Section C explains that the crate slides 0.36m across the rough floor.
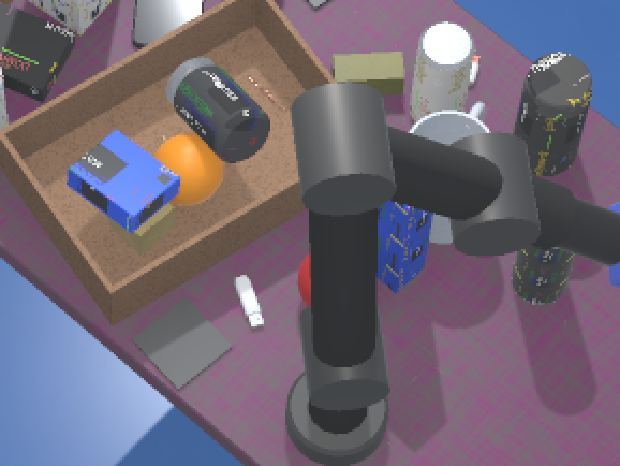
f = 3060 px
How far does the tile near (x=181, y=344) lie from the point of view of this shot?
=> 2.88m
